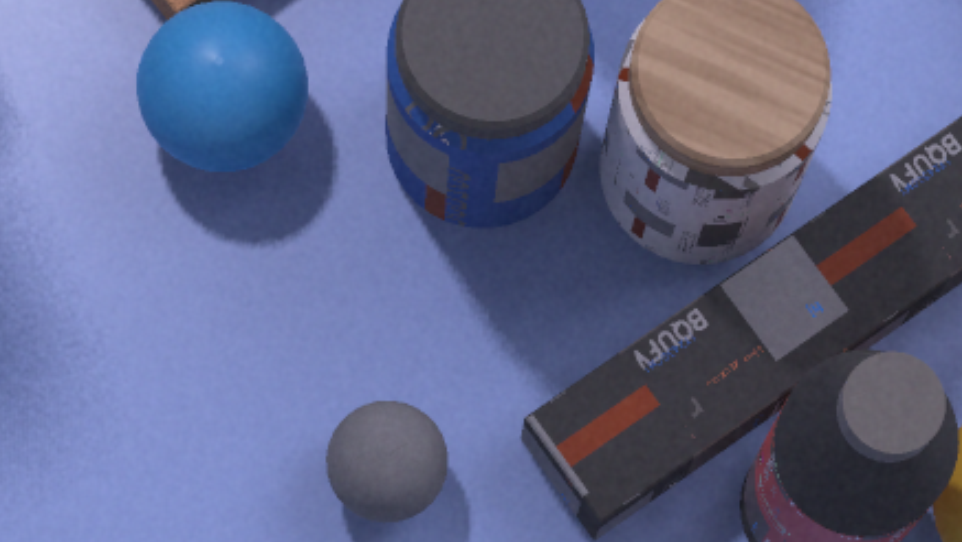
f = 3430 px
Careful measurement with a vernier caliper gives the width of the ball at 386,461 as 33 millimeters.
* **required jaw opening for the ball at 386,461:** 33 millimeters
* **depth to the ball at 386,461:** 930 millimeters
